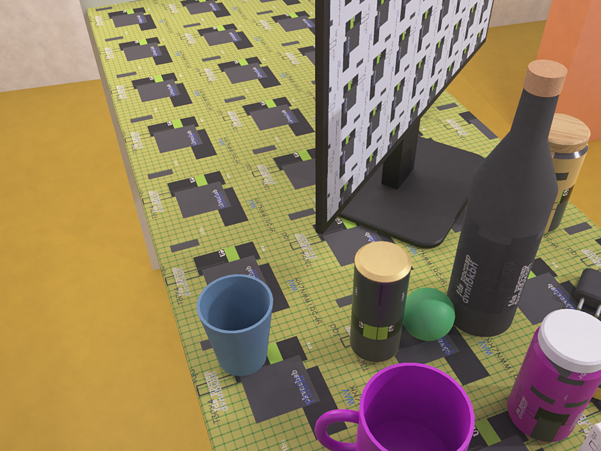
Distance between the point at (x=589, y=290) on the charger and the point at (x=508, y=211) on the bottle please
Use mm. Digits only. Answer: 218
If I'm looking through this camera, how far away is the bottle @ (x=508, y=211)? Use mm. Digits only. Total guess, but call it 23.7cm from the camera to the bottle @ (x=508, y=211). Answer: 532
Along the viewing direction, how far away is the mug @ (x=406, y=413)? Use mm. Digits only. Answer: 567
